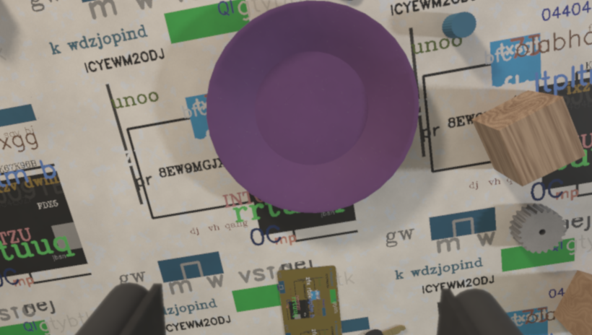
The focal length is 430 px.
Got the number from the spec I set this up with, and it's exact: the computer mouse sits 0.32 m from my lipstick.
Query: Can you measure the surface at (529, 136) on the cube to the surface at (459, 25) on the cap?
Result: Approximately 0.095 m.
